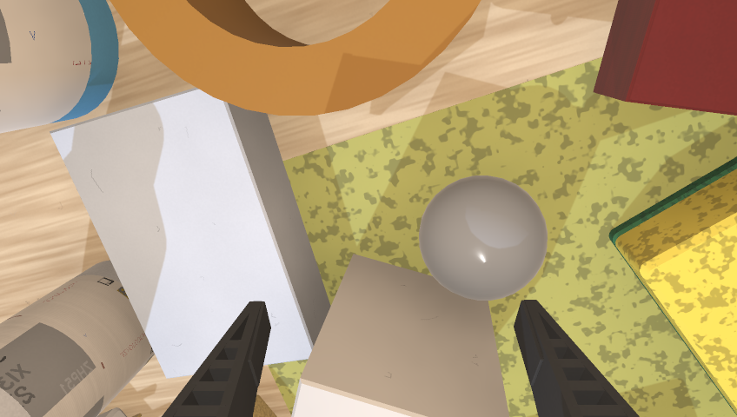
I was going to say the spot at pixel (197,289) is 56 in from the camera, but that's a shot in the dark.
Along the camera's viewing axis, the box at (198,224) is 6.4 in out.
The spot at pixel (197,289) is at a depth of 6.7 in.
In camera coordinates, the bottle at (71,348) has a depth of 6.4 in.
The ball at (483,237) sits 5.4 in from the camera.
